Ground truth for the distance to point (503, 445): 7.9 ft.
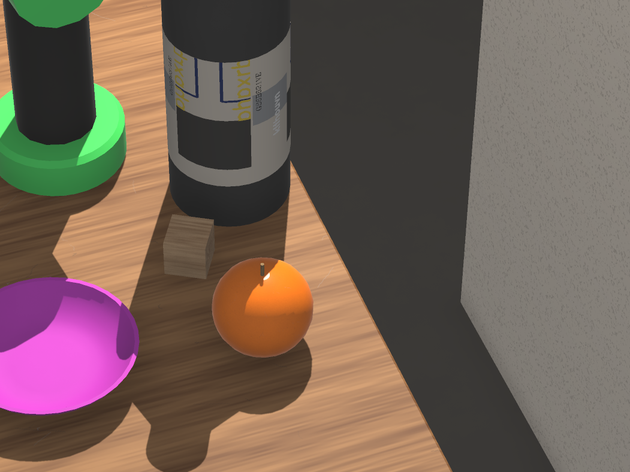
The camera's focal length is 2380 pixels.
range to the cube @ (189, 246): 5.4 ft.
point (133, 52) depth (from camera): 6 ft.
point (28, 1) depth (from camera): 5.2 ft.
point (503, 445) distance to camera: 7.9 ft.
